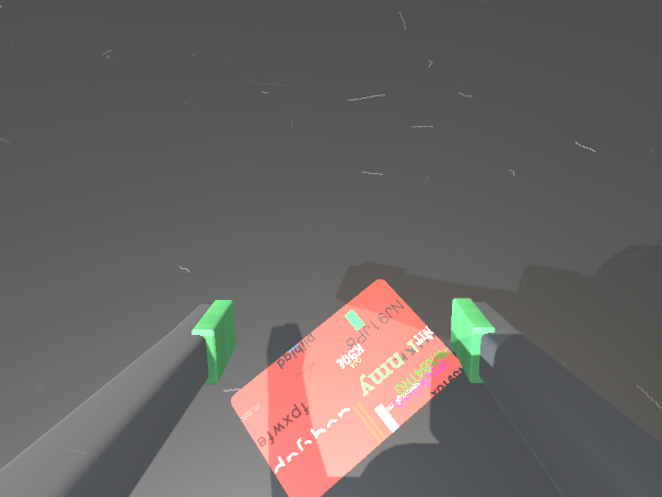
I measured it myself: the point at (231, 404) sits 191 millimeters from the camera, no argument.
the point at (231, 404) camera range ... 191 millimeters.
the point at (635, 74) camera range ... 230 millimeters.
